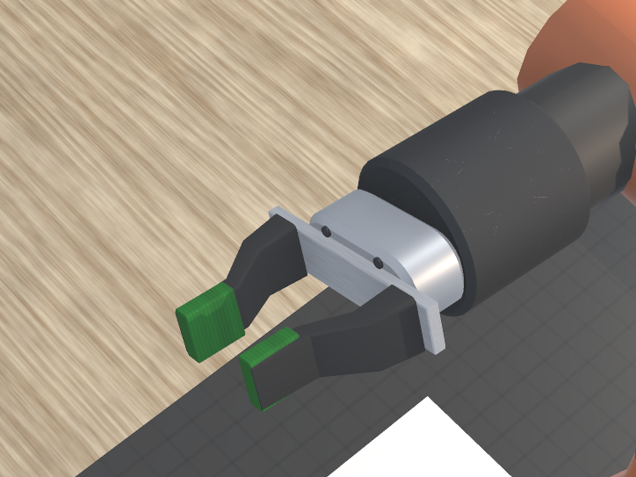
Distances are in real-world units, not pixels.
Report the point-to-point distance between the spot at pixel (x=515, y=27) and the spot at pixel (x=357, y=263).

About 152.8cm.

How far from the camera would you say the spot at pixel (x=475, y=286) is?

About 62.5cm.

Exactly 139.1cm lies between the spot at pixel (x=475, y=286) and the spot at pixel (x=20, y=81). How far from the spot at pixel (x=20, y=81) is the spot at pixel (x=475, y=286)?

139.1cm.

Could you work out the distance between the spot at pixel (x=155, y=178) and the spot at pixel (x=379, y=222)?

About 124.2cm.

